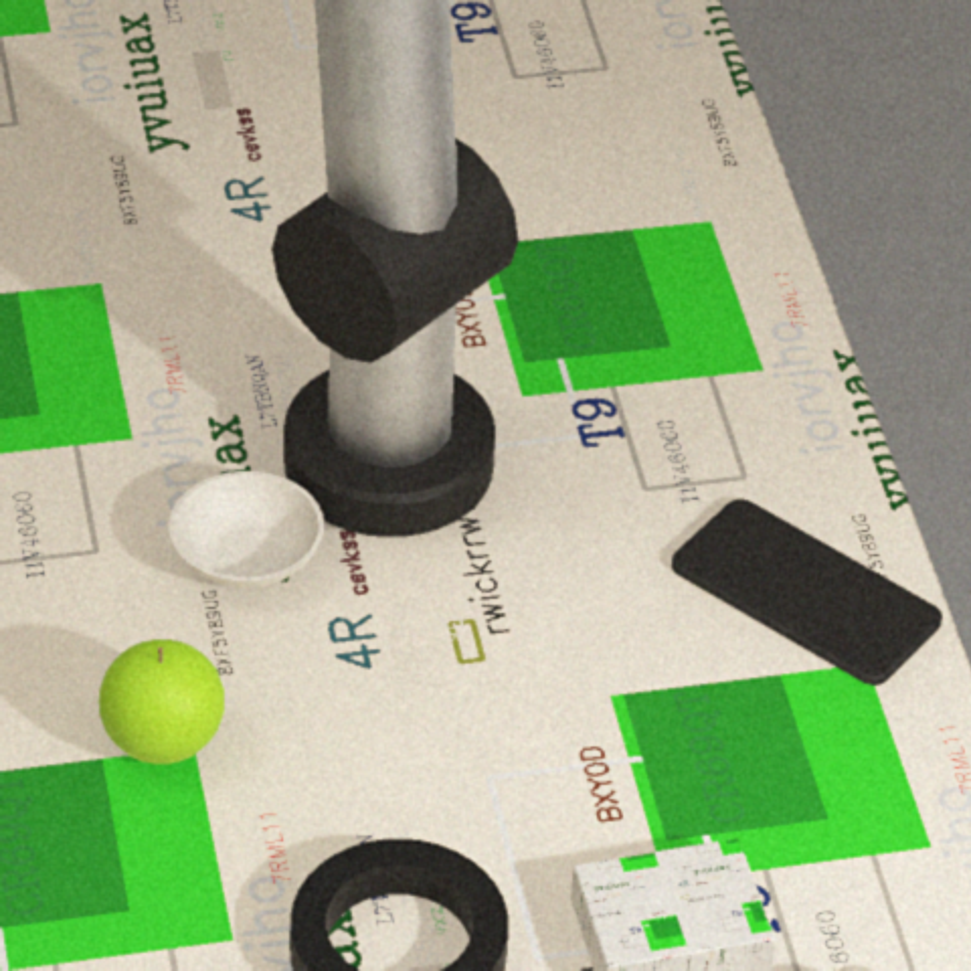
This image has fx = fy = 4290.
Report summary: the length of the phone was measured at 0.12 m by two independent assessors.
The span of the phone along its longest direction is 0.12 m.
